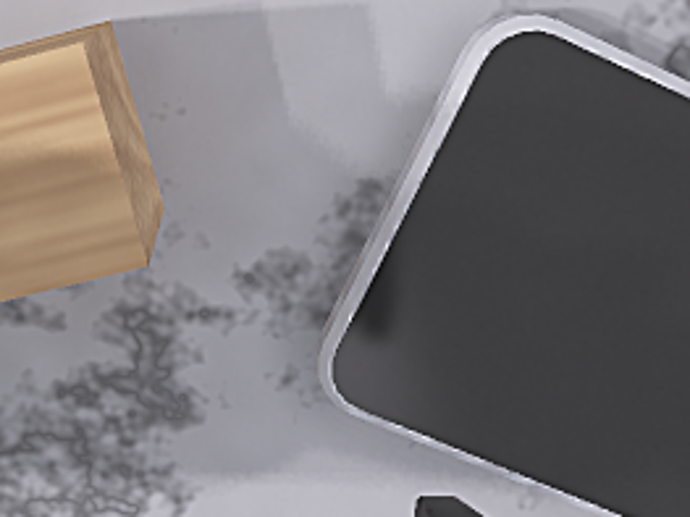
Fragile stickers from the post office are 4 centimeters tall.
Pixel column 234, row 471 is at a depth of 19 centimeters.
